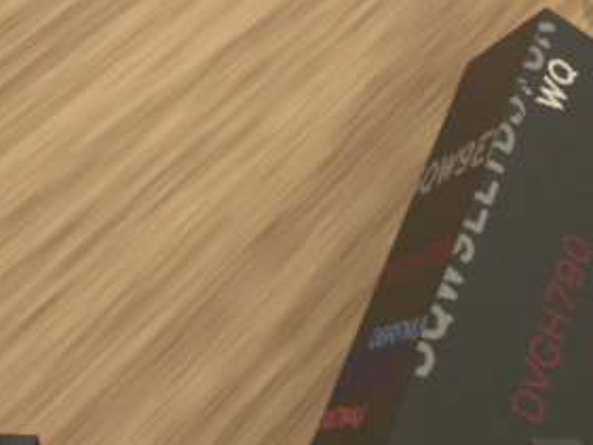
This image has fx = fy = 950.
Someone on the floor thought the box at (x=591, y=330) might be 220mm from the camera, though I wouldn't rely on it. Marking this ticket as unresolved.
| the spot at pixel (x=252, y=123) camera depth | 234mm |
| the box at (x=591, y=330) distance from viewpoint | 209mm |
